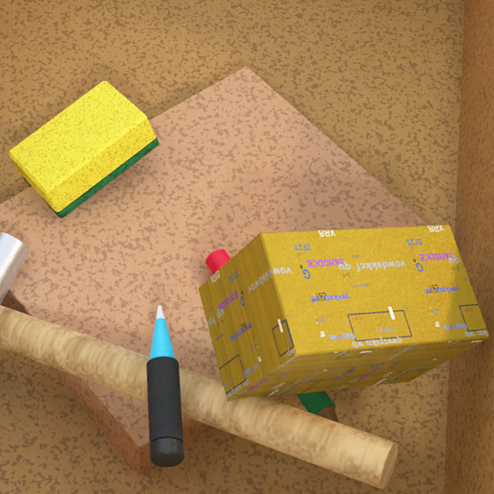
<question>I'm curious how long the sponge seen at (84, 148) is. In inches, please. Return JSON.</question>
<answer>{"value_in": 3}</answer>
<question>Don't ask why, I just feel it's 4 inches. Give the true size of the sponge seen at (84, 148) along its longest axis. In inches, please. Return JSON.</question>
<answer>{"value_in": 3}</answer>
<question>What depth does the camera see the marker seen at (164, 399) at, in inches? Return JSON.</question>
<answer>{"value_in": 25}</answer>
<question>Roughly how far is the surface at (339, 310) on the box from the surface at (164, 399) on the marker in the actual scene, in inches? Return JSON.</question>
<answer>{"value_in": 4}</answer>
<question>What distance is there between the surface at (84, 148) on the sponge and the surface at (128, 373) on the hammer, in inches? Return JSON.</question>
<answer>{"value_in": 7}</answer>
